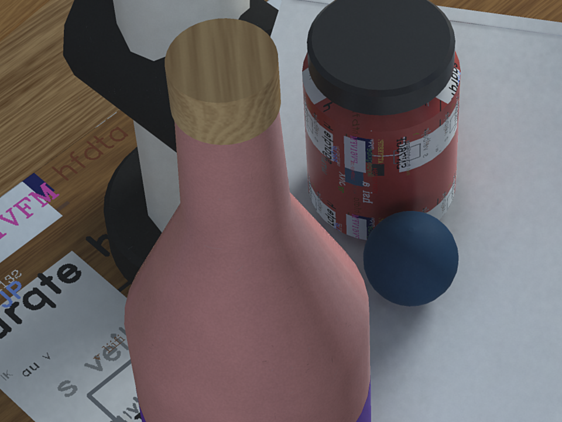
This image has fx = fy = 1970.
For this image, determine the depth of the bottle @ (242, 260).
The depth is 56.1 centimeters.
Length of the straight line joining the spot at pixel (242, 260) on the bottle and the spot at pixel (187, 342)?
Estimated: 3.5 centimeters.
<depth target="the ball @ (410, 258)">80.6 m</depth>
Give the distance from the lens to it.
I think there's been a mix-up: it looks like 80.6 centimeters, not 80.6 m.
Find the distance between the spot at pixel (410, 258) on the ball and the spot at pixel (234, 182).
Around 27.8 centimeters.
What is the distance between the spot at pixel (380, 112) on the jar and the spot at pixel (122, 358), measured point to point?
43.4 centimeters or so.
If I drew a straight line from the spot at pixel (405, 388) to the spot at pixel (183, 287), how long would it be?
Roughly 25.5 centimeters in a straight line.
